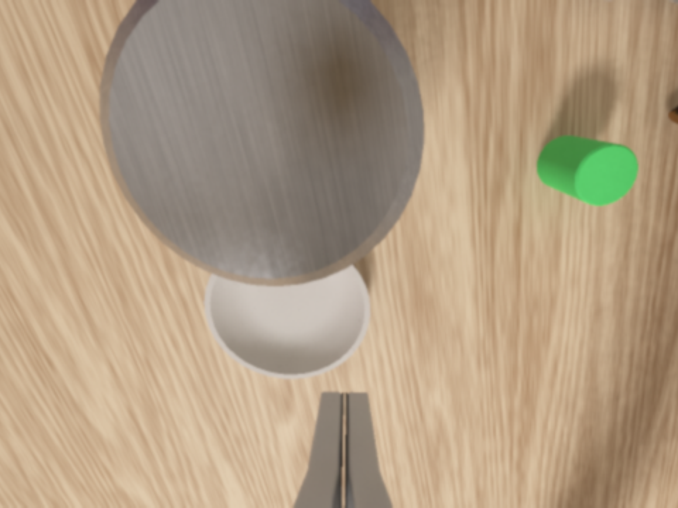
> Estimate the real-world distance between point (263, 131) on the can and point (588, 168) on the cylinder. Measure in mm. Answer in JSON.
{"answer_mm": 147}
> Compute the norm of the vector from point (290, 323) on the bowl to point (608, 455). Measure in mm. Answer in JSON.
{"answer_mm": 244}
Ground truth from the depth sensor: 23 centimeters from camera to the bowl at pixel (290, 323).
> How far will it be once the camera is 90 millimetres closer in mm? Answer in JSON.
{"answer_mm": 140}
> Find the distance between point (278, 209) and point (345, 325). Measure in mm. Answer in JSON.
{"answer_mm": 150}
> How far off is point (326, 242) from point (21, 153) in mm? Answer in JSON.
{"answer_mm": 197}
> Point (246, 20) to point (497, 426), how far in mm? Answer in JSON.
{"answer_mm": 279}
